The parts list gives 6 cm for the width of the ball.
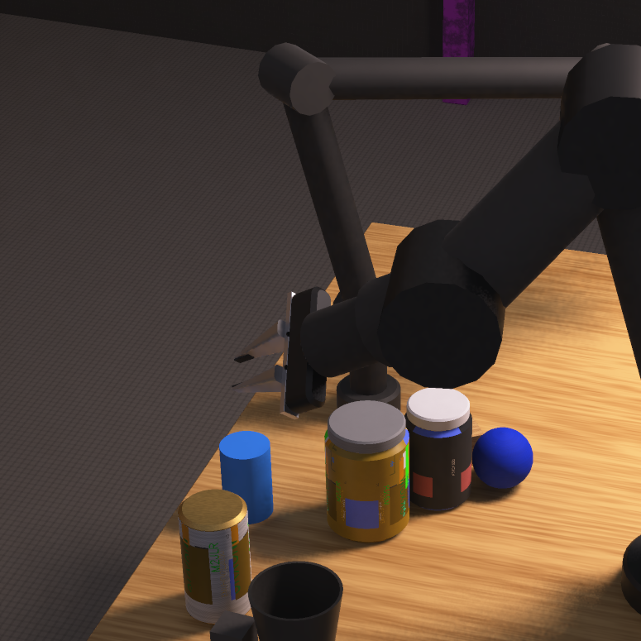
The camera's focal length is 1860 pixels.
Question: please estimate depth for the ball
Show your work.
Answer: Real size = 6.0 cm (your figure)
Edges: (472, 458), (533, 458)
Apparent size = 533 - 472 = 61 px
Distance = focal length * real size / apparent size = 1860 * 6.0 / 61 = 183.0 cm
